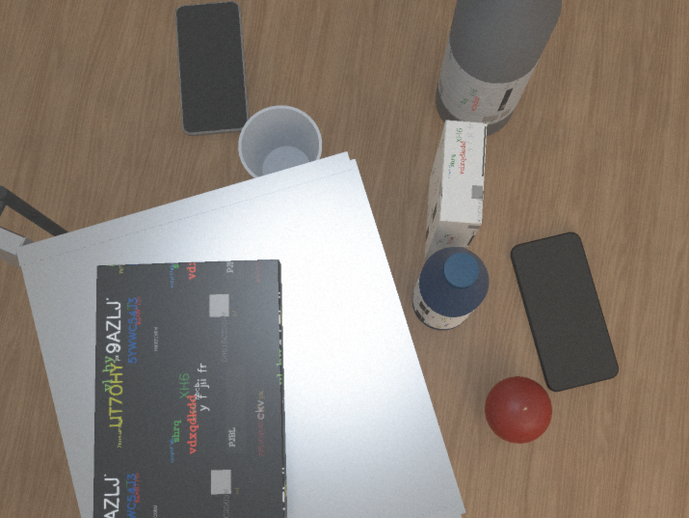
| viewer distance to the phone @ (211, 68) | 1.002 m |
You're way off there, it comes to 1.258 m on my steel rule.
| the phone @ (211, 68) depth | 1.258 m |
